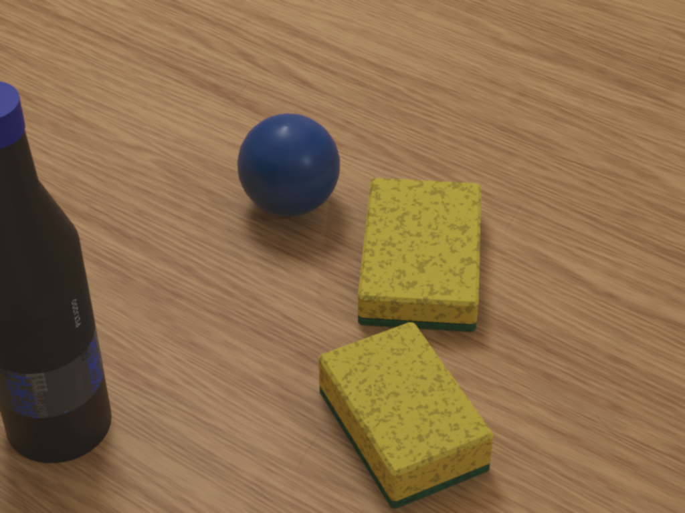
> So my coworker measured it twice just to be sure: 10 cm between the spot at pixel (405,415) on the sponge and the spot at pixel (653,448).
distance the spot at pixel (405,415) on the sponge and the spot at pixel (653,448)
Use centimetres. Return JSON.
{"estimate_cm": 10}
